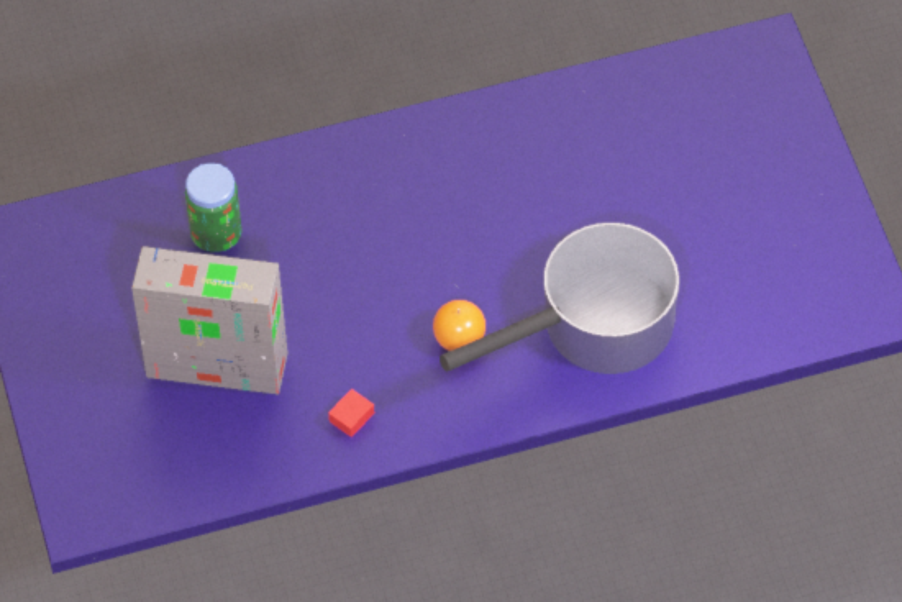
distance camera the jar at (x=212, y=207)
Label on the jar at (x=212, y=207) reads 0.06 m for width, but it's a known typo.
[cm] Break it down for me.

Physical size ≈ 6.5 cm
Opposite edges: (187, 210), (237, 205)
Size in pixels = √((237 − 187)² + (210 − 205)²) = 50 px
Focal length ≈ 3710 px
Depth = focal length × physical size / size in pixels = 3710 × 6.5 / 50 = 482.3 cm
